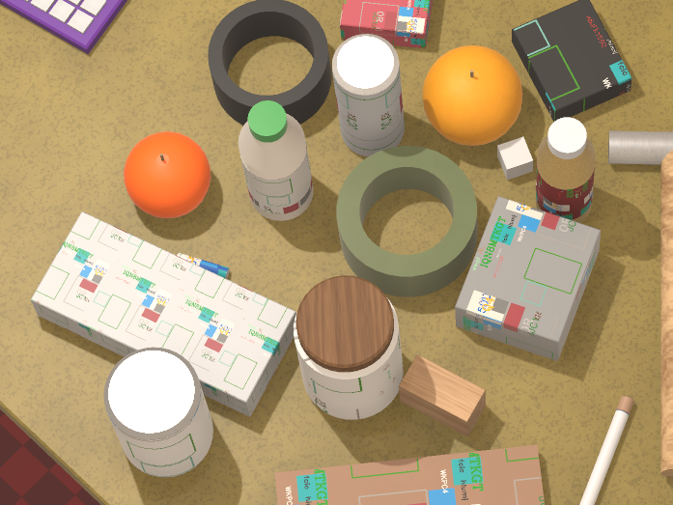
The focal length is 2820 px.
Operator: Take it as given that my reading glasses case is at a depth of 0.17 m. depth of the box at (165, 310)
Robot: roughly 2.25 m
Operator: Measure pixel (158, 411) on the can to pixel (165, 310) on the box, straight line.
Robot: roughly 0.13 m
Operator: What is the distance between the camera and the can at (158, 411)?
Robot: roughly 2.15 m
